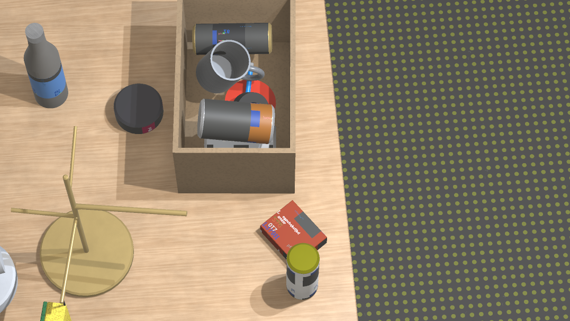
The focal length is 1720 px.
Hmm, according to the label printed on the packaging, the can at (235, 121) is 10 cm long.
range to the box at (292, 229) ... 232 cm
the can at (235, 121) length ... 10 cm
